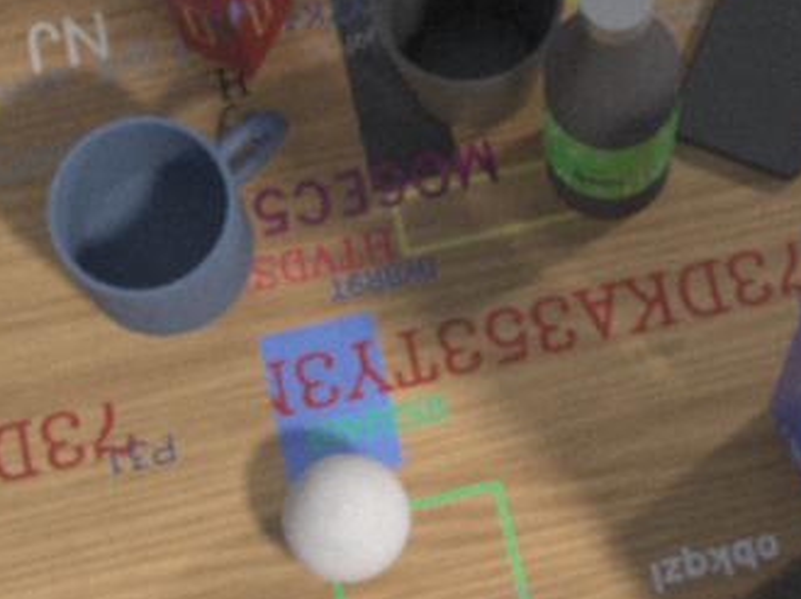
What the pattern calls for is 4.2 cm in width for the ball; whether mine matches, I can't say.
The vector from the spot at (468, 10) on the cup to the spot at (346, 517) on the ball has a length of 26.2 cm.
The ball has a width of 5.4 cm.
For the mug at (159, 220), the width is 9 cm.
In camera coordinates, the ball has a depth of 116.3 cm.
